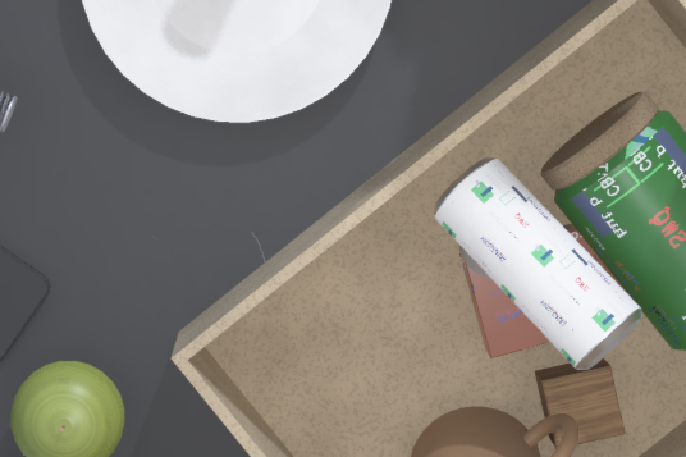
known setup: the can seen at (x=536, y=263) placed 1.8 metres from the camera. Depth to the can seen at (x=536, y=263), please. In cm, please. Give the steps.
Distance from the camera ≈ 180.0 cm, as given
Answer: 180.0 cm
